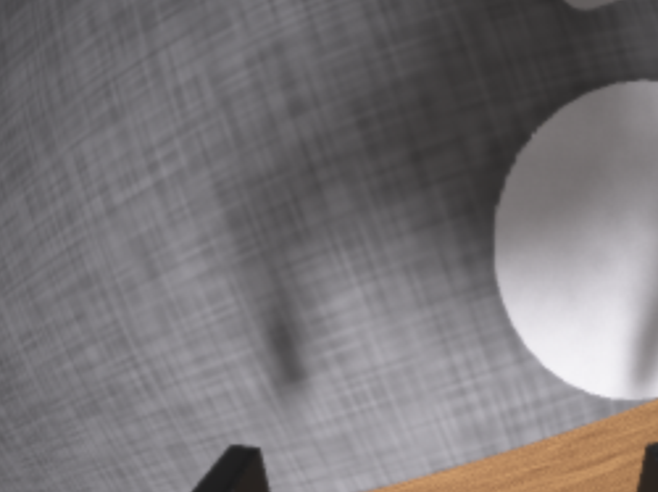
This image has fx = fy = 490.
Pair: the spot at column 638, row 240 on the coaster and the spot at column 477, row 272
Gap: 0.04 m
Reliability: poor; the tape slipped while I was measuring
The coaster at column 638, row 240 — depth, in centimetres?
I'd say 10.8 cm.

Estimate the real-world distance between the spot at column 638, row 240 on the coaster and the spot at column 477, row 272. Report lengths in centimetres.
About 4.3 cm.

